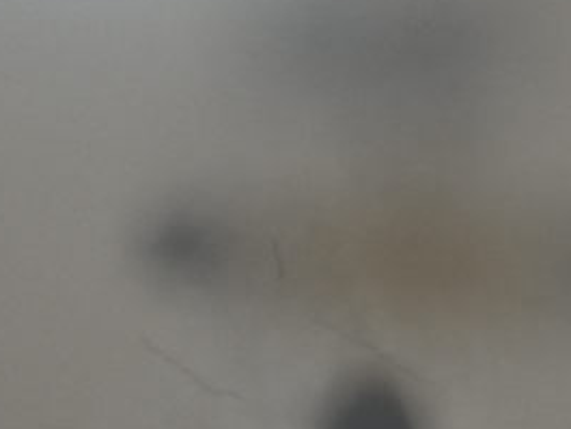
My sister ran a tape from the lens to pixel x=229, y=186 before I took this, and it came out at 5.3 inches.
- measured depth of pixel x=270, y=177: 5.3 inches.
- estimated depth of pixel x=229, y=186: 5.3 inches.
